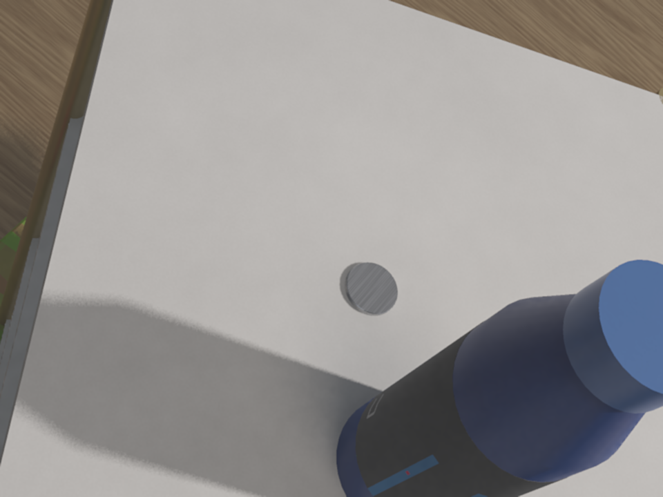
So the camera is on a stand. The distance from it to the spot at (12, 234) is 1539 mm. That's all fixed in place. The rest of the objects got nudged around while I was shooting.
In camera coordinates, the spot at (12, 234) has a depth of 1539 mm.
